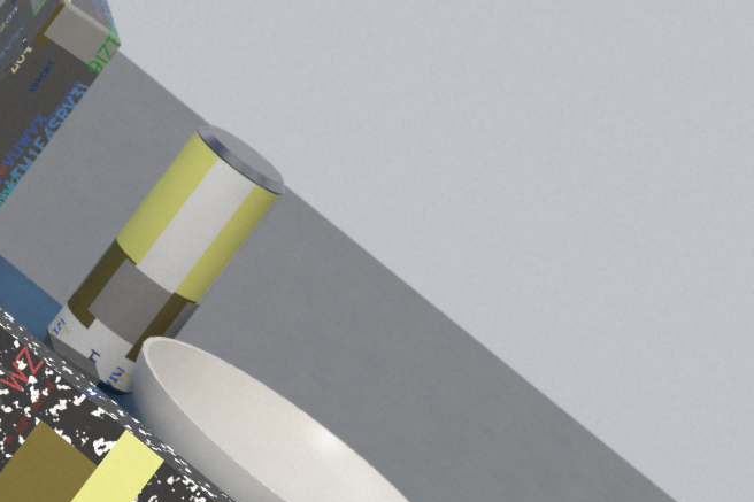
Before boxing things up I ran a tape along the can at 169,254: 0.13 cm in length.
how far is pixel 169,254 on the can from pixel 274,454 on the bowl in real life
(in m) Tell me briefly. Around 0.12 m.
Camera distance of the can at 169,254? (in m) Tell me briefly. Somewhere near 2.87 m.
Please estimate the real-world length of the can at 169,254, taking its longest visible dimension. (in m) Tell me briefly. Roughly 0.13 m. The 0.13 cm figure must have the wrong number or unit.
